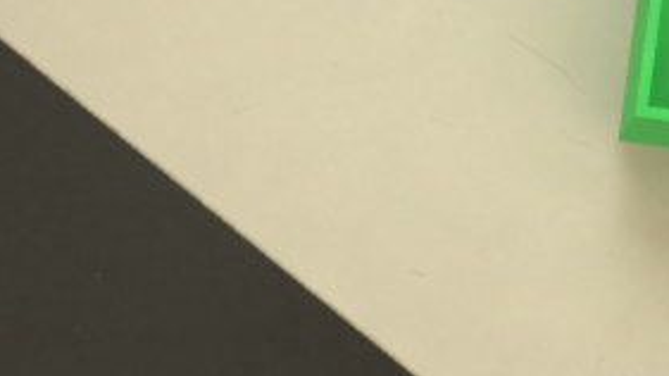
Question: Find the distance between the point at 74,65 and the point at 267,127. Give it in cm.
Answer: approx. 10.2 cm

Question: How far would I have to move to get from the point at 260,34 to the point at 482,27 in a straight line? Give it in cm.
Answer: approx. 10.8 cm

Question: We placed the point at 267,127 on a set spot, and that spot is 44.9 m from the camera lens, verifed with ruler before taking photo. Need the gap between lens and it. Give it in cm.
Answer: 44.9 m can't be right. It looks like about 44.9 cm.

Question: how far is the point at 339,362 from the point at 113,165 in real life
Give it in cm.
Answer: approx. 35.8 cm

